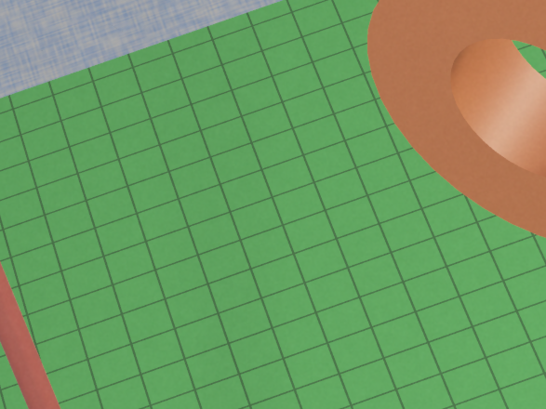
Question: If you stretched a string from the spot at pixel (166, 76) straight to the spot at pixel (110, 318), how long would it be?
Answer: 4.7 in.

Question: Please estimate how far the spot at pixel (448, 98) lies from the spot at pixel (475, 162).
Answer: 0.6 in.

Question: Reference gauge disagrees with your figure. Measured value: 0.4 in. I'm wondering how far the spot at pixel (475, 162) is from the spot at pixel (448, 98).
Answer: 0.4 in.

